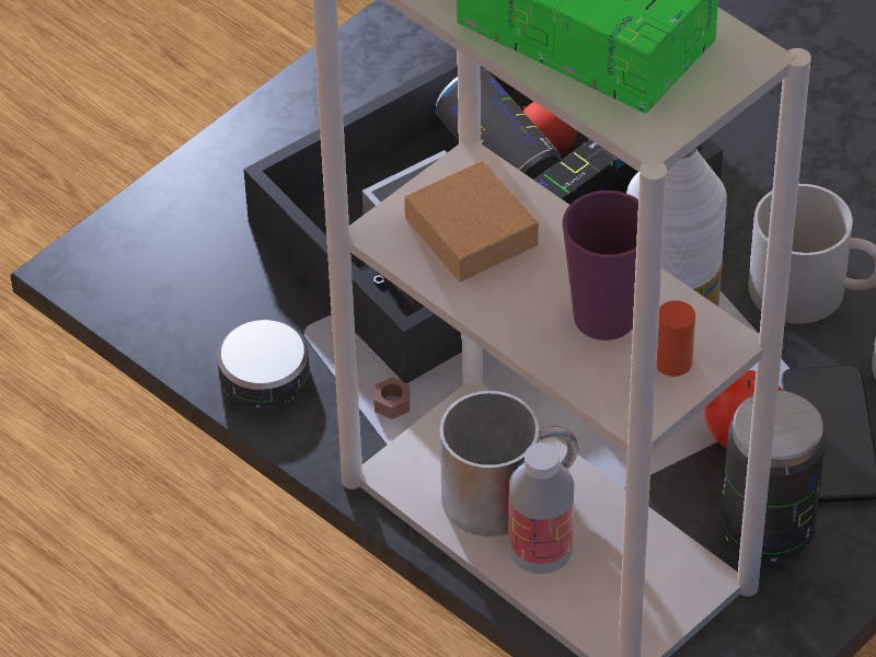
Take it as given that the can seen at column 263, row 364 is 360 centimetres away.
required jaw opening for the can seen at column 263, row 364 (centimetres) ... 10
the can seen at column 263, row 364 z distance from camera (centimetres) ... 360
